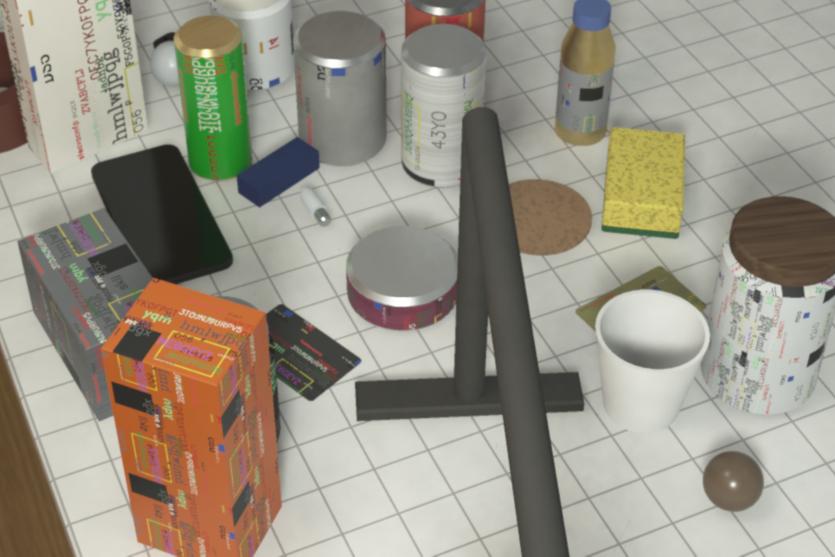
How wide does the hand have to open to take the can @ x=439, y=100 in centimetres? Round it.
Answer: 6 cm.
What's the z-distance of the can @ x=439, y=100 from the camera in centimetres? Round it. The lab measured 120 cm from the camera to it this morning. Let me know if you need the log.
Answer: 120 cm.
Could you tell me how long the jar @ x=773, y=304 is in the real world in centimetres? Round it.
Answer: 15 cm.
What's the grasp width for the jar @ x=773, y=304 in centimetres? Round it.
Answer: 8 cm.
